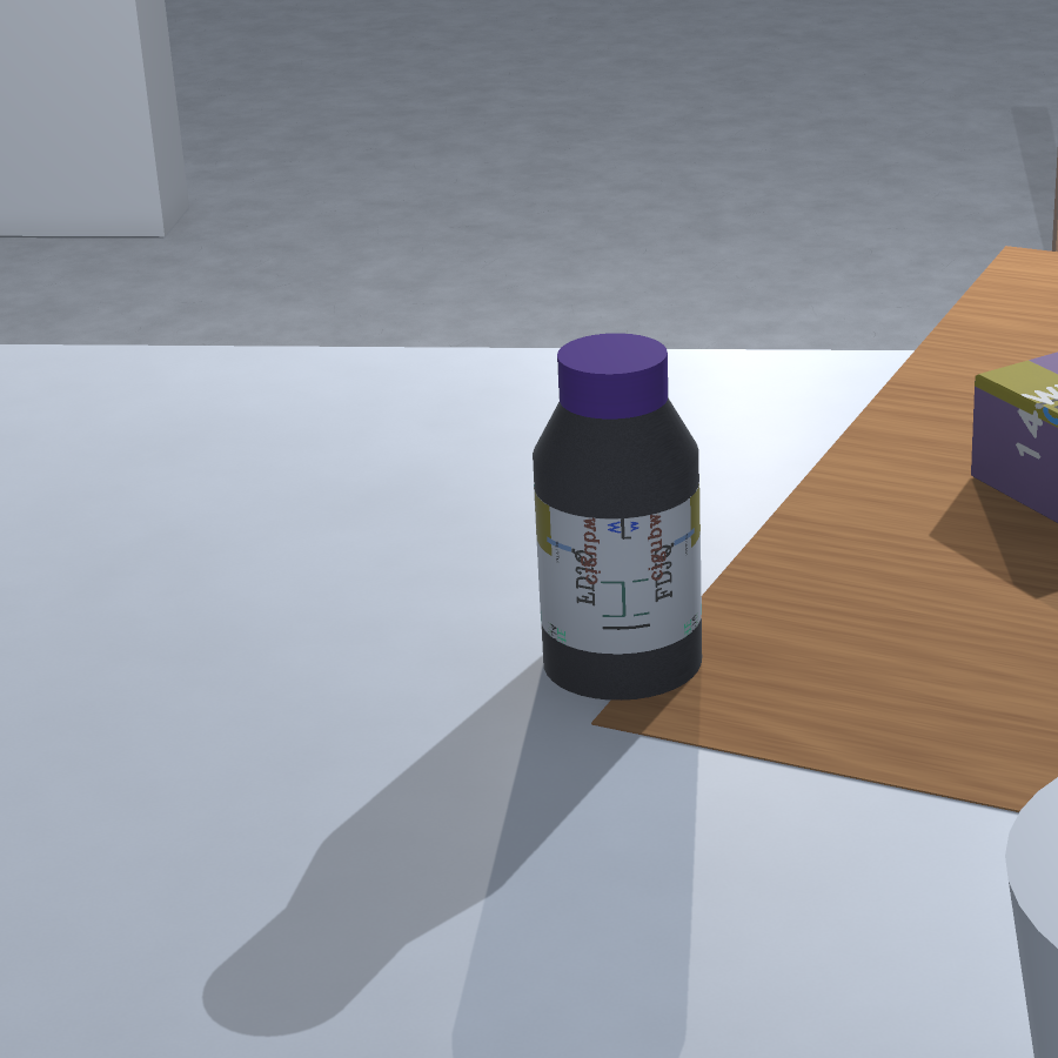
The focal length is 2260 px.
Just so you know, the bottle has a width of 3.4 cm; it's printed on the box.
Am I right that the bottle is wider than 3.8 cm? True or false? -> false
